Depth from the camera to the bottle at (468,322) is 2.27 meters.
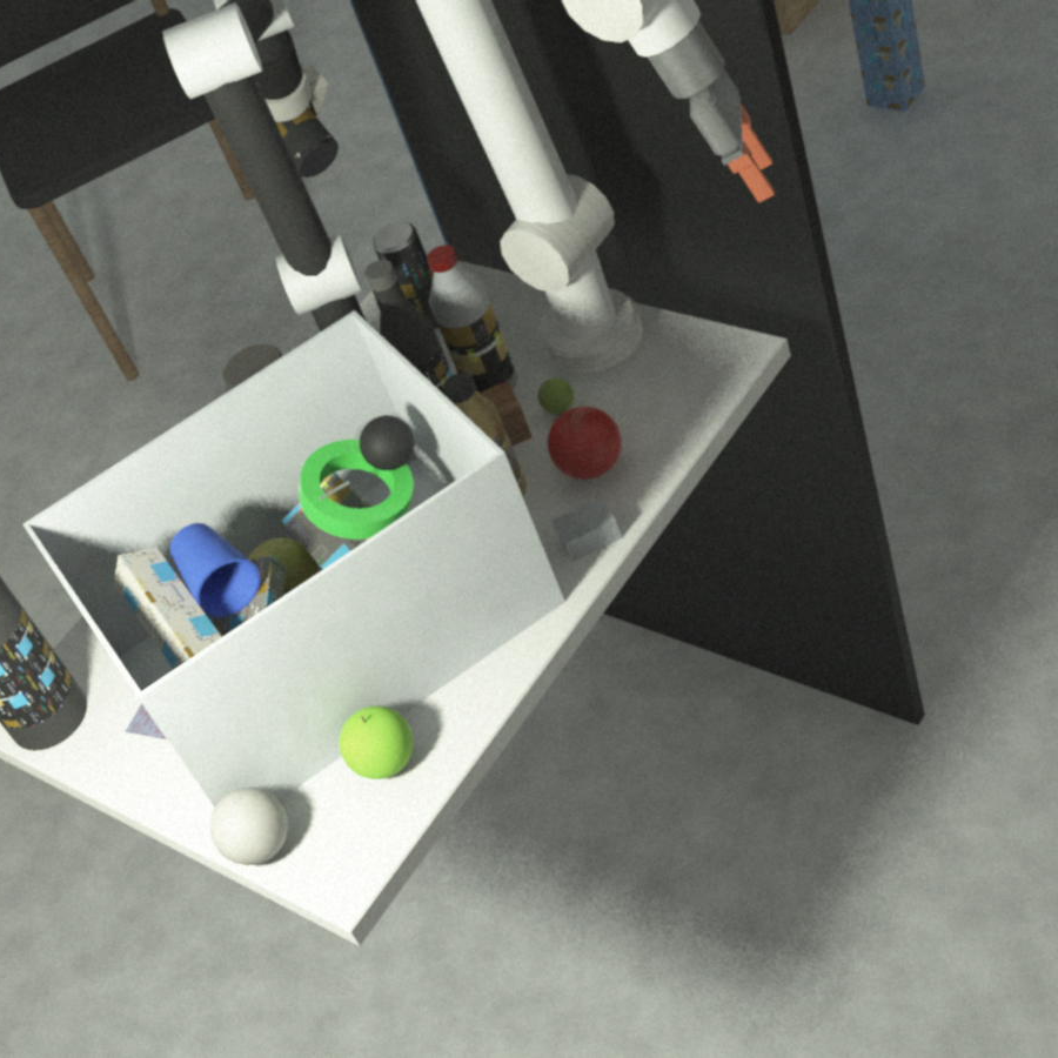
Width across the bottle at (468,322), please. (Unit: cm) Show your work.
Distance from the camera ≈ 227.0 cm, as given
Edge pixels: (439, 331), (493, 310)
Size in the image = sqrt((493 - 439)^2 + (331 - 310)^2) = 58 px
Focal length ≈ 1920 px
Physical size = distance from the camera * size in the image / focal length = 227.0 * 58 / 1920 = 6.9 cm
